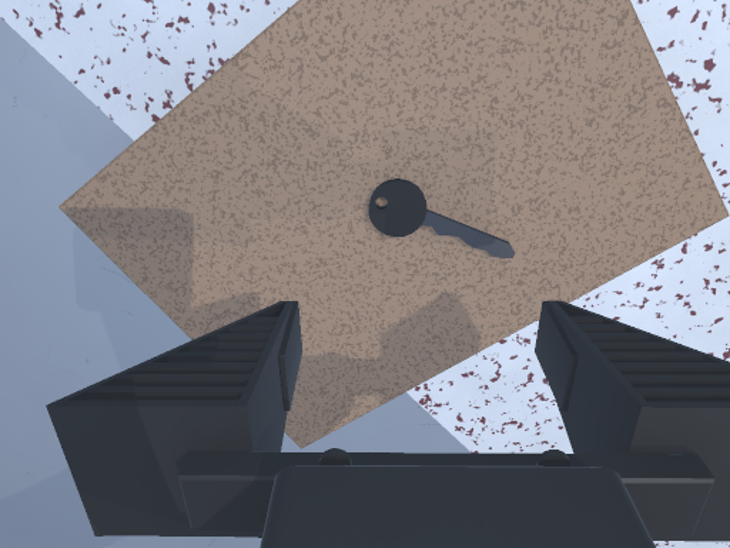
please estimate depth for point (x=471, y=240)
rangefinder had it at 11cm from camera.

11cm

